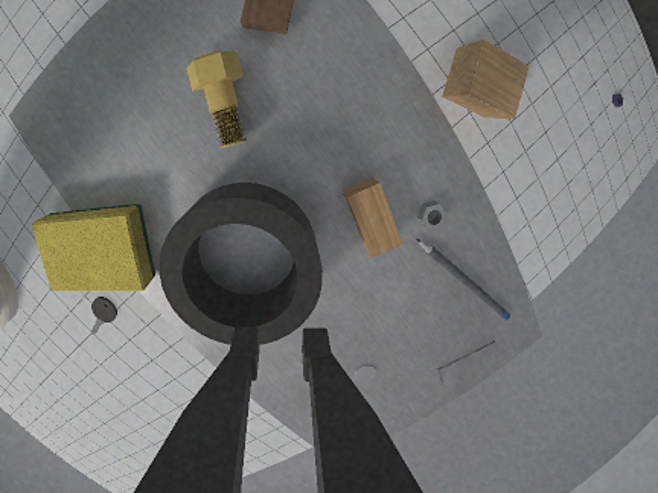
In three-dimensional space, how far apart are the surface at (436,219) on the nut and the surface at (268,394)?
approximately 0.226 m
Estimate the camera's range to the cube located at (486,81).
approximately 0.197 m
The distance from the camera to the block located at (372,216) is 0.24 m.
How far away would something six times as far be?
1.44 m
